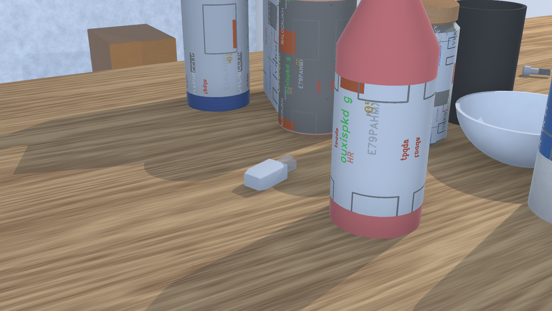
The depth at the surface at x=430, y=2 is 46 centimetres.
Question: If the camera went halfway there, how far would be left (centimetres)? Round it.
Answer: 23 centimetres.

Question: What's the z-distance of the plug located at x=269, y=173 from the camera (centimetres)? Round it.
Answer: 42 centimetres.

